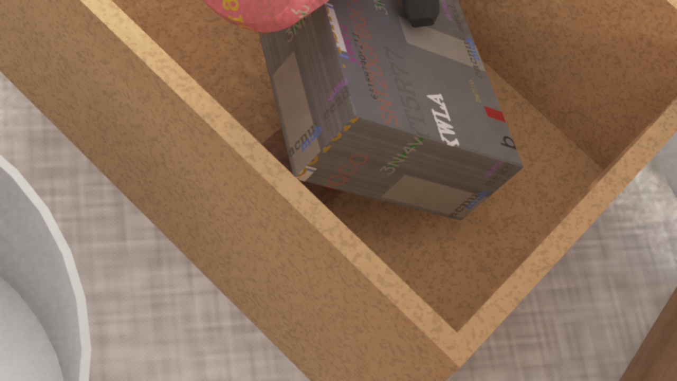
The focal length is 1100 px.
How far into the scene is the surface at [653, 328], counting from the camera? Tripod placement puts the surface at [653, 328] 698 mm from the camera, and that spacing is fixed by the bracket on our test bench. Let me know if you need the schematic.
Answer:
698 mm
